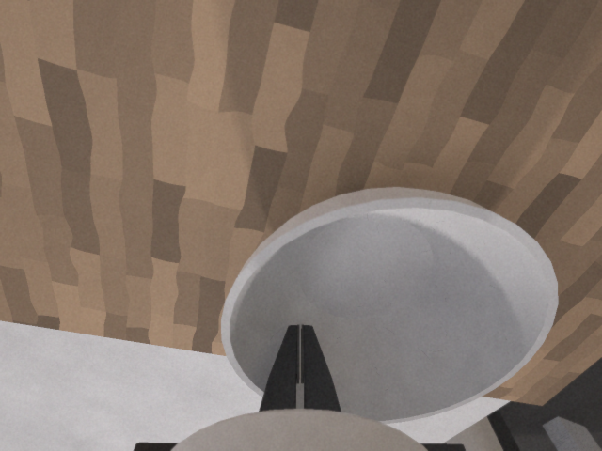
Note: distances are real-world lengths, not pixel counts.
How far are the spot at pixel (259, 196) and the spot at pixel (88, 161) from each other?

roughly 2.6 inches

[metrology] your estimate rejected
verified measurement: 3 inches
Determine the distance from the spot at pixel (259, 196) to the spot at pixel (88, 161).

3 inches

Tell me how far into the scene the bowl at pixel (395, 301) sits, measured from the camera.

roughly 7 inches

